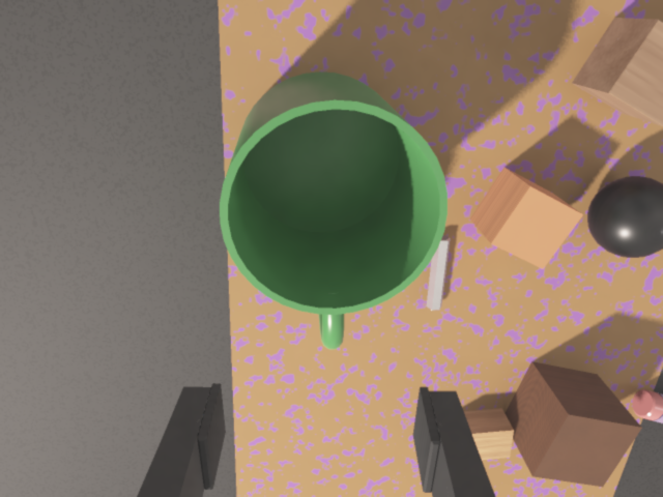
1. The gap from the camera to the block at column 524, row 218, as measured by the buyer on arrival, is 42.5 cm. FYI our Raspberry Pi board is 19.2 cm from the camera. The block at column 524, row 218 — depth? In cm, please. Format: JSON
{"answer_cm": 42.5}
